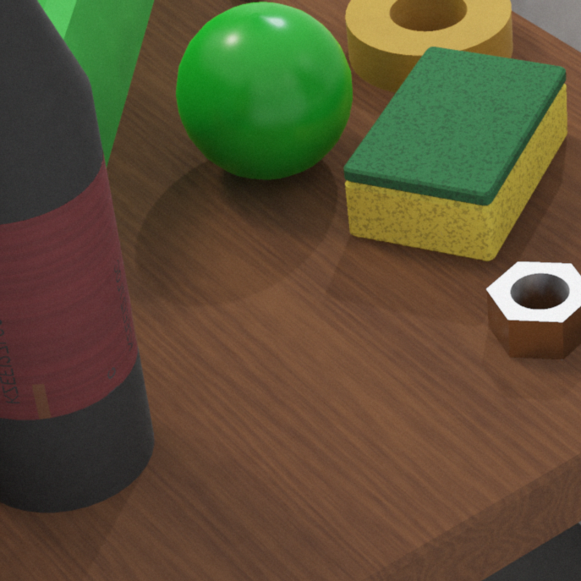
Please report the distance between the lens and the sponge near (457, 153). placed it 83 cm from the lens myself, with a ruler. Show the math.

Distance: about 83.0 cm (from the question)
No estimate is needed, so the answer is 83.0 cm.
